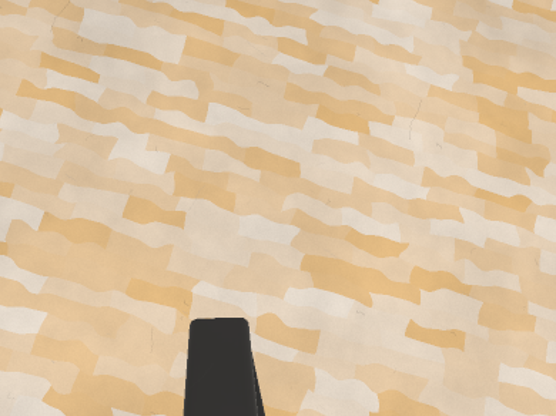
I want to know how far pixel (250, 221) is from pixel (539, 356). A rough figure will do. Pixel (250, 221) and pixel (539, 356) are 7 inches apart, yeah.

According to the information above, 7 inches.

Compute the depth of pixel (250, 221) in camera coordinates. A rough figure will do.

Depth: 14 inches.

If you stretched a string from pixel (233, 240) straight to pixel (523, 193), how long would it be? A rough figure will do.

I get 7 inches.

